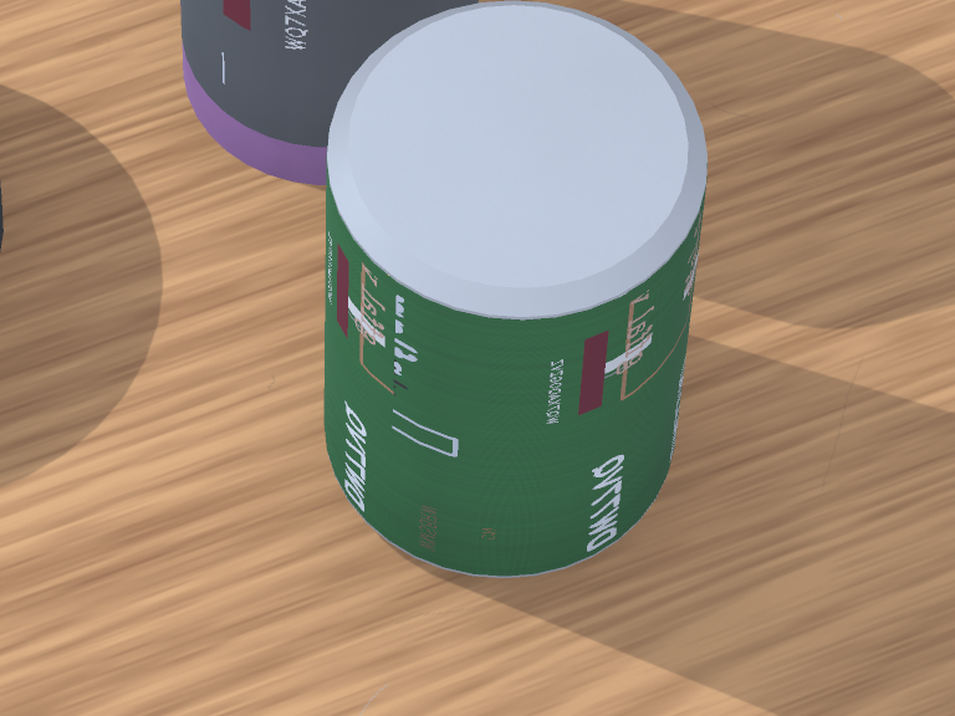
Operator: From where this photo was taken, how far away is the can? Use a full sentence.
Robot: The camera is separated from the can by 97.6cm.
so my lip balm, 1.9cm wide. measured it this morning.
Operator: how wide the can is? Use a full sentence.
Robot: The width of the can is 7.2cm.
